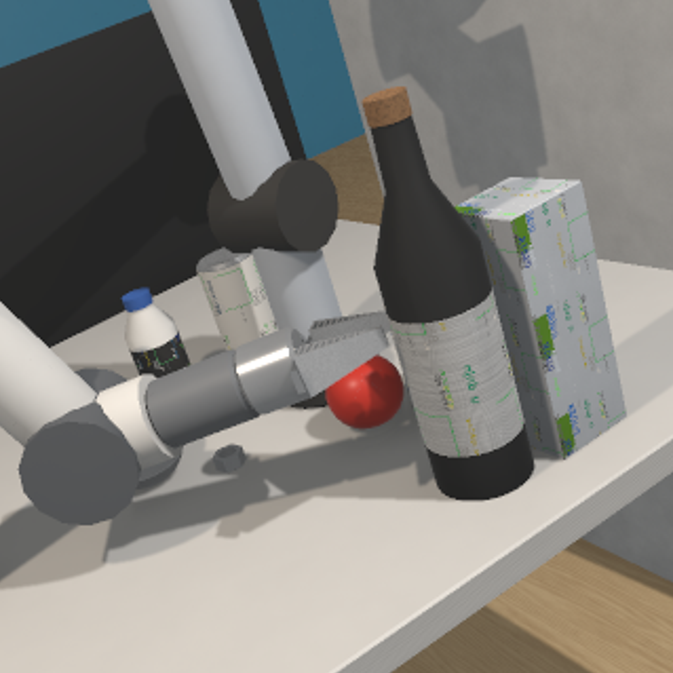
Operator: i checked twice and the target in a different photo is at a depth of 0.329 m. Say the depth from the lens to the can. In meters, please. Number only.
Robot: 1.053
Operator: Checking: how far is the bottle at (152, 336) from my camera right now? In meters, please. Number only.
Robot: 1
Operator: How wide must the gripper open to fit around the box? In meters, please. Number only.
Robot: 0.077
